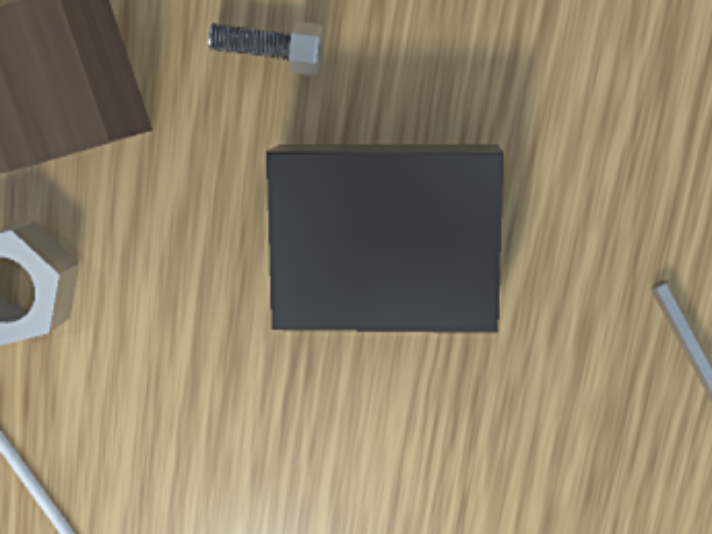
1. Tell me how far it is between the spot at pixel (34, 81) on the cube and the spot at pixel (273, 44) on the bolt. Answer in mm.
65 mm
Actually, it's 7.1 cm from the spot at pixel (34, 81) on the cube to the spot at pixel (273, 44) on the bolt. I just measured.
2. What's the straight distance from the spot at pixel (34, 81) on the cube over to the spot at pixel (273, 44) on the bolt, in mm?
71 mm
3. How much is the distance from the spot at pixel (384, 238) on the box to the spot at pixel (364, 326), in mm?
29 mm
